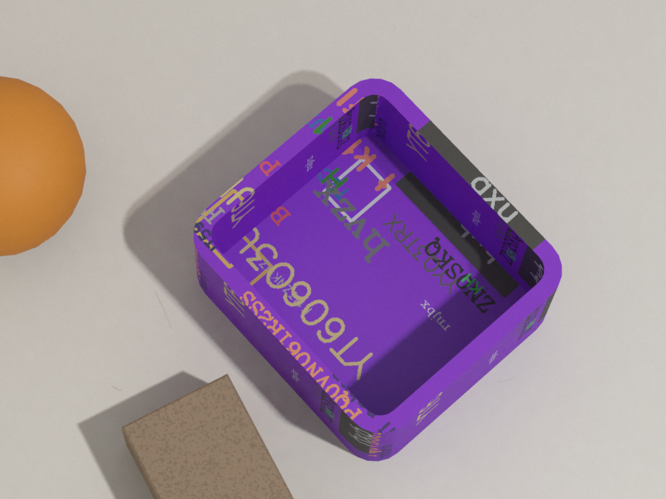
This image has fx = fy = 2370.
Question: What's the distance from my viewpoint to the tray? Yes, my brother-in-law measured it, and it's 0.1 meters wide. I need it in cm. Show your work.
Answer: Physical size = 10.0 cm (your figure)
Edges: (268, 363), (478, 170)
Apparent size = sqrt((478 - 268)^2 + (363 - 170)^2) = 285 px
Distance from the camera = focal length * physical size / apparent size = 2370 * 10.0 / 285 = 83.2 cm
